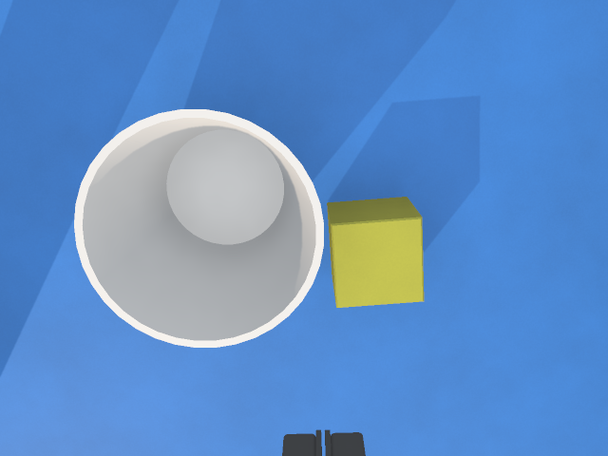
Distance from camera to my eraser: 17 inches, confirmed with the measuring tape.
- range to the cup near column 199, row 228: 11.7 inches
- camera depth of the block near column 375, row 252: 10.3 inches
